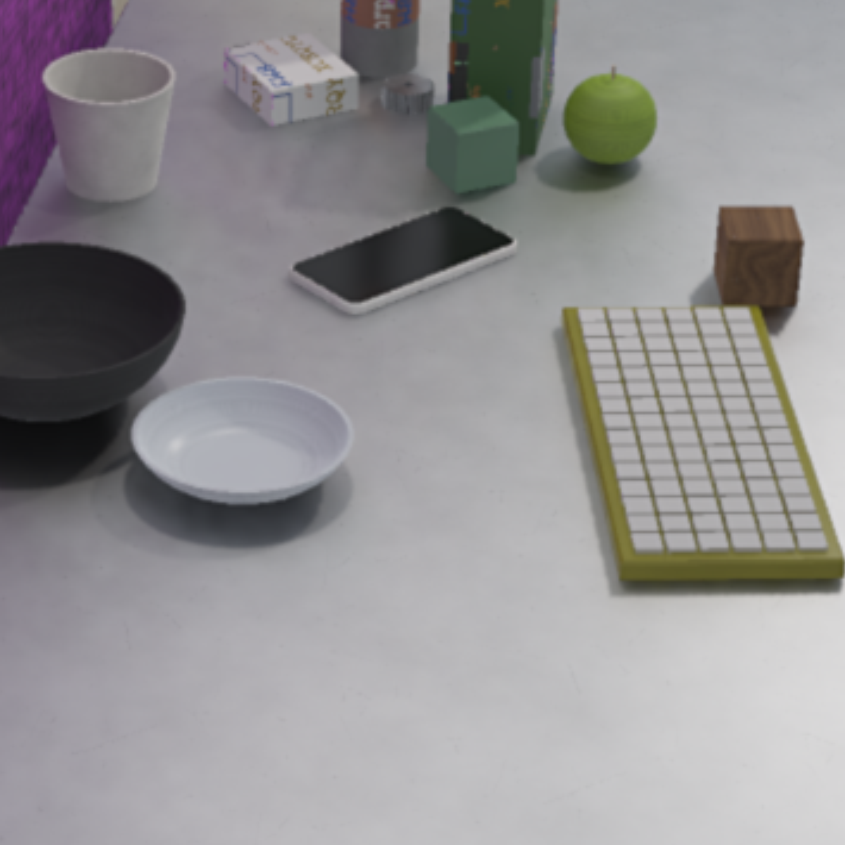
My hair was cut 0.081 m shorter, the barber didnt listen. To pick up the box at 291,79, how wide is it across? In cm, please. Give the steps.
Depth ~ 230.4 cm
Opposite edges: (233, 90), (348, 68)
Size in the image = sqrt((348 - 233)**2 + (90 - 68)**2) = 117 px
Focal length ~ 3100 px
Actual size = depth * size in the image / focal length = 230.4 * 117 / 3100 = 8.7 cm
